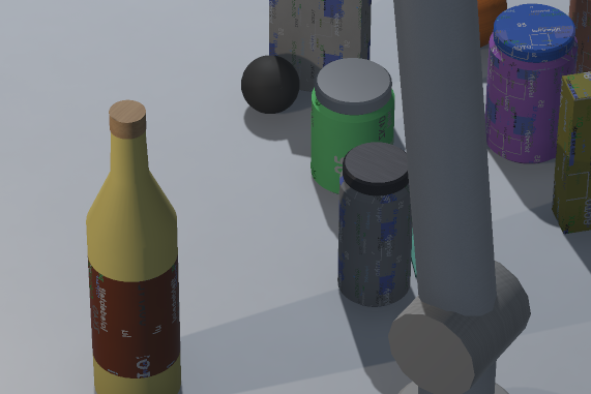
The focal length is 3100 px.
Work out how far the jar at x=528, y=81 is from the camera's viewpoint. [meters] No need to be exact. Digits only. 2.9
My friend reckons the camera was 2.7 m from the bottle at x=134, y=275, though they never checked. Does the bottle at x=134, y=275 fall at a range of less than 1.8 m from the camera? No.
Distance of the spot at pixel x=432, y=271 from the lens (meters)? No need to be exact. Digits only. 2.5
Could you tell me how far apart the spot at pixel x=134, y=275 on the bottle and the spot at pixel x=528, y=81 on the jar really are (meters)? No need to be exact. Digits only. 0.5
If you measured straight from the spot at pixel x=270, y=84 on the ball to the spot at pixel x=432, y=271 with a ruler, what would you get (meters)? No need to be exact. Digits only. 0.5
